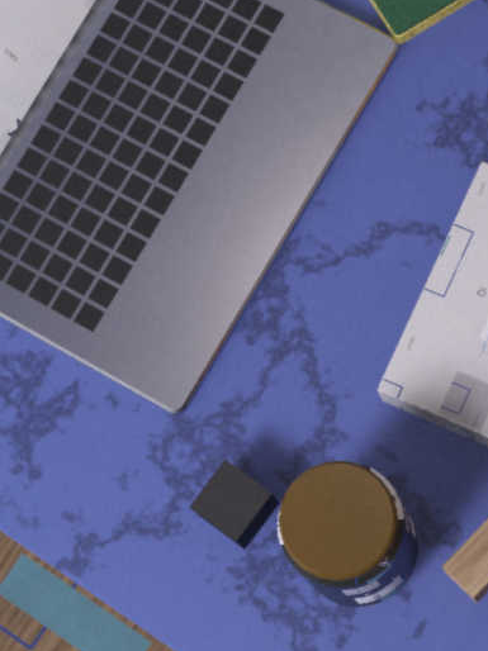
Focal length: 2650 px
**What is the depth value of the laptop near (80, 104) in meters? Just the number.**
1.87

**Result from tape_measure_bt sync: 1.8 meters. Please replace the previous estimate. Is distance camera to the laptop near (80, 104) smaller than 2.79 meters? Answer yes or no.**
yes

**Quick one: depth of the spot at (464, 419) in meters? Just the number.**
1.68

